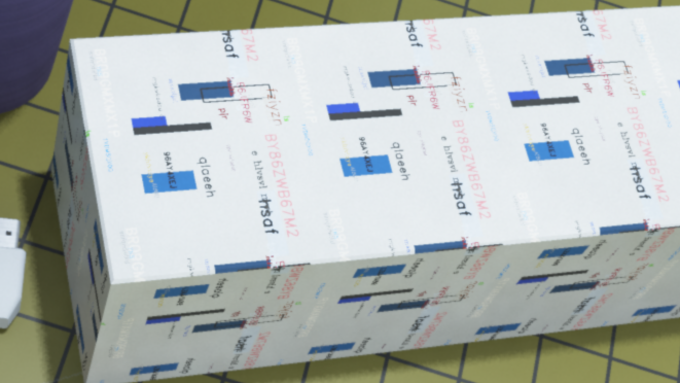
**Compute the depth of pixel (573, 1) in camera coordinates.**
About 521 mm

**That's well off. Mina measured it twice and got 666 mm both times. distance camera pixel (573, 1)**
666 mm

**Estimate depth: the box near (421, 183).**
About 491 mm

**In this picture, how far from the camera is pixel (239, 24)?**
About 616 mm

